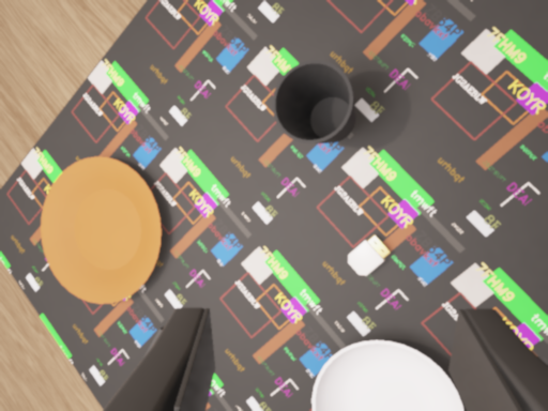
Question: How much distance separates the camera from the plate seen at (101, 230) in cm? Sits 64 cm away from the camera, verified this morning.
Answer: 64 cm

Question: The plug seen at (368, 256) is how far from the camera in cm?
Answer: 50.7 cm

